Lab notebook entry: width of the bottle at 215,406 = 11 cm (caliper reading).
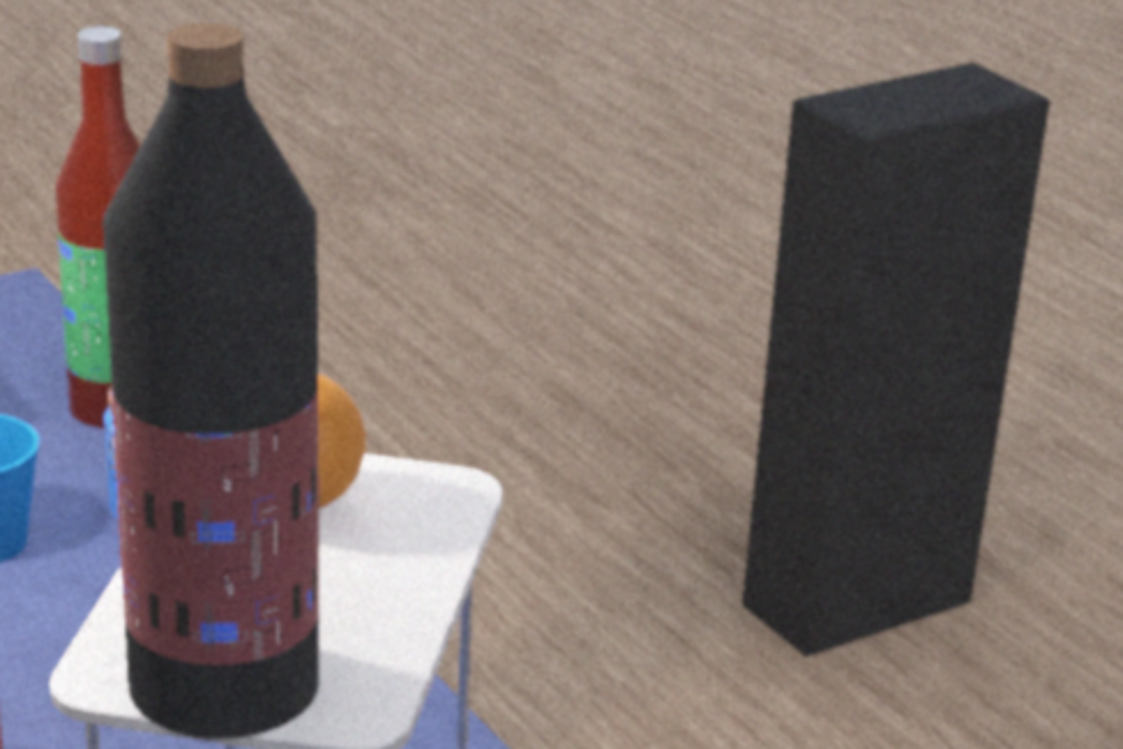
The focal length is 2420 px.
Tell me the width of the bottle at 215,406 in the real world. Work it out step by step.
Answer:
Actual size ≈ 11.0 cm (given)
No estimate is needed, so the answer is 11.0 cm.
